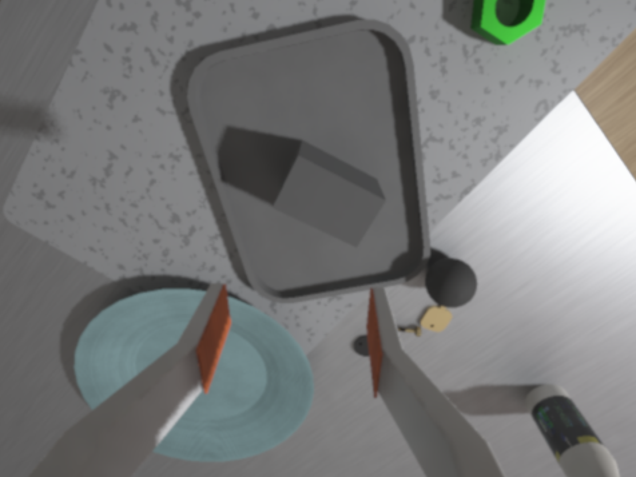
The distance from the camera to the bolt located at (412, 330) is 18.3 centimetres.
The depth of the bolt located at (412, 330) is 18.3 centimetres.
